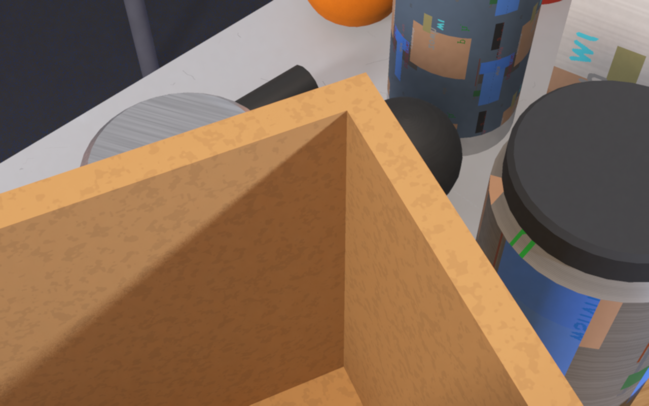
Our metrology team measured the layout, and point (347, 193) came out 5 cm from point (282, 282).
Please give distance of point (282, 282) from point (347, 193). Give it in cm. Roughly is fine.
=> That's given as 5 cm.
